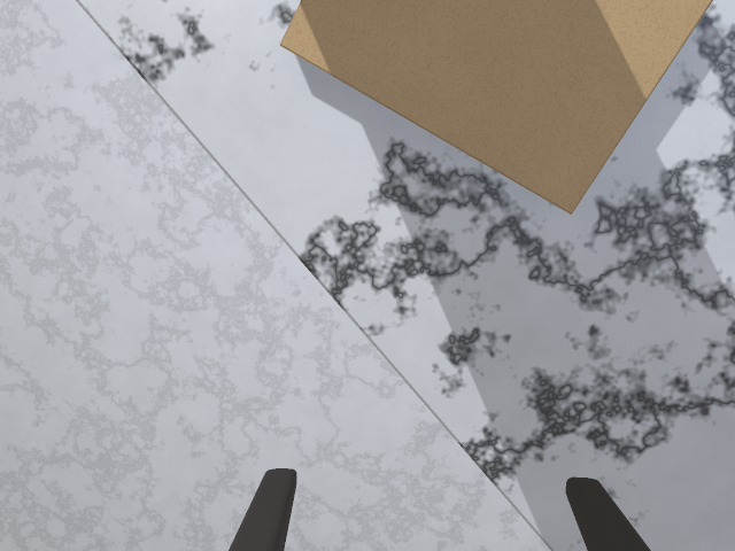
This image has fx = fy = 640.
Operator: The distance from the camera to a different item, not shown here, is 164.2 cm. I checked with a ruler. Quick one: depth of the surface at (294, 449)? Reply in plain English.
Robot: Relative to the camera, the surface at (294, 449) sits at a depth of 119.3 cm.
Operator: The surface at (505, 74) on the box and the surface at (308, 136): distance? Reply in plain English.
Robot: The 3D distance between the surface at (505, 74) on the box and the surface at (308, 136) comes to 9.6 cm.
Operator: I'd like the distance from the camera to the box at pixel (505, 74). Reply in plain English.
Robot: Along the camera's viewing axis, the box at pixel (505, 74) is 26.4 cm out.
